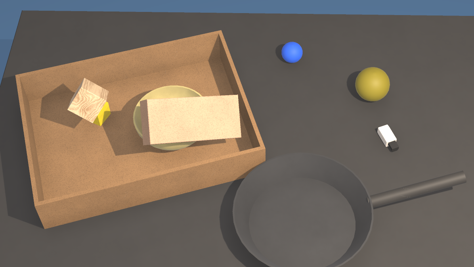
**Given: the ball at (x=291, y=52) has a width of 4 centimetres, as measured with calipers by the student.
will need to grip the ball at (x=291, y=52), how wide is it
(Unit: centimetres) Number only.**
4

